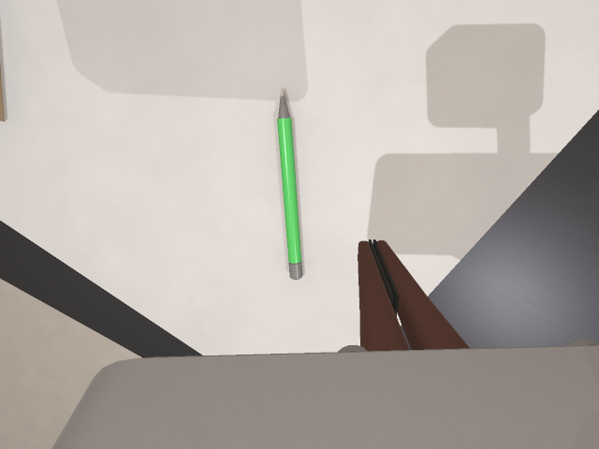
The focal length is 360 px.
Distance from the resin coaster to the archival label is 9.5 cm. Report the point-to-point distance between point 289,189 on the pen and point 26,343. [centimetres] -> 156.6
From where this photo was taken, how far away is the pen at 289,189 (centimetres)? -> 22.5
